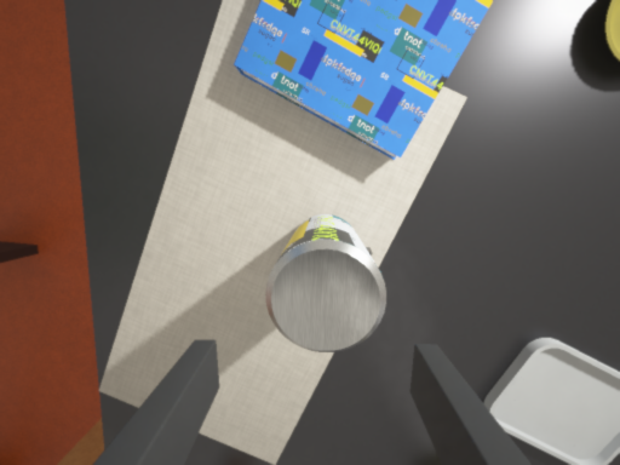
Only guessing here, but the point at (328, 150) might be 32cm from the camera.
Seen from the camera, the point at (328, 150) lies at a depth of 24cm.
